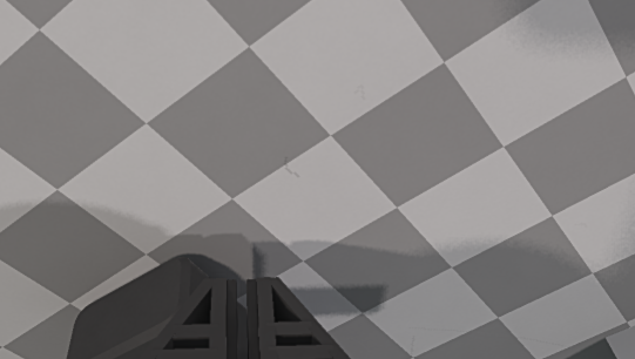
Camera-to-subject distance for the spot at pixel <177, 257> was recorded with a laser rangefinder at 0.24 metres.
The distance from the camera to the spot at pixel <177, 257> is 0.24 metres.
